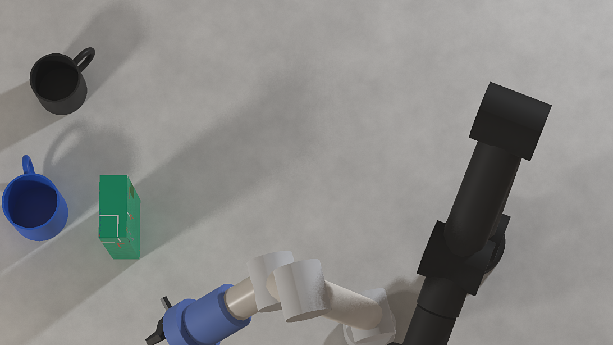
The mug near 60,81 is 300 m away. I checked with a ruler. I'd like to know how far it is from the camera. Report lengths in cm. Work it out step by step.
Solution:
300 m can't be right, so I'll go by the picture.
Physical span: about 8.4 cm
Endpoints: (30, 72), (86, 83)
Span in pixels = sqrt((86 - 30)^2 + (83 - 72)^2) = 57 px
Focal length: about 2080 px
Distance = focal length * physical span / span in pixels = 2080 * 8.4 / 57 = 306.5 cm
